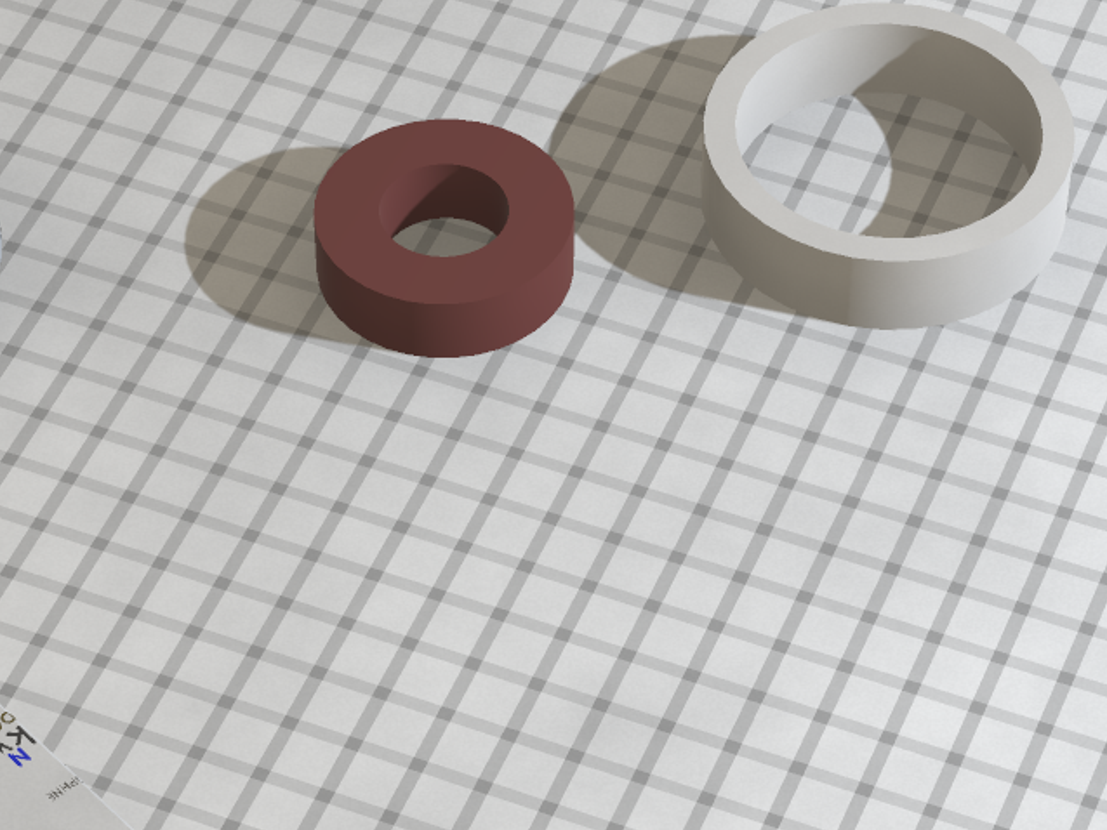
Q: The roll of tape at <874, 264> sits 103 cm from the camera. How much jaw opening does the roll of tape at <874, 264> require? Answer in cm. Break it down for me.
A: Distance from the camera ~ 103.0 cm, as given
Edge pixels: (703, 147), (1069, 184)
Apparent span = sqrt((1069 - 703)**2 + (184 - 147)**2) = 368 px
Focal length ~ 4480 px
Actual span = distance from the camera * apparent span / focal length = 103.0 * 368 / 4480 = 8.5 cm
